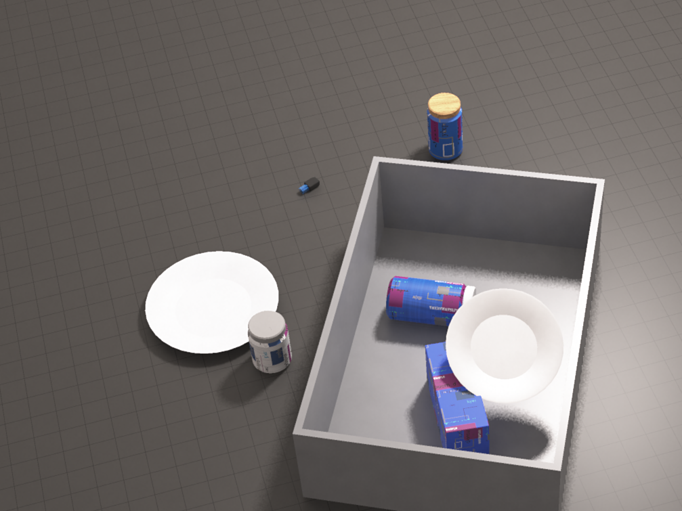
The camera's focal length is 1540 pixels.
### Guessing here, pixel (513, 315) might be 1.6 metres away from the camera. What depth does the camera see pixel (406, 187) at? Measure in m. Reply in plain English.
Its depth is about 2.72 metres.

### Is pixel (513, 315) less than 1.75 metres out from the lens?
No.

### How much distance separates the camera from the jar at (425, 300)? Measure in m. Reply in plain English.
2.59 metres, roughly.

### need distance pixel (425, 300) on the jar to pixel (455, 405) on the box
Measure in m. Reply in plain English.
It comes to 0.25 metres.

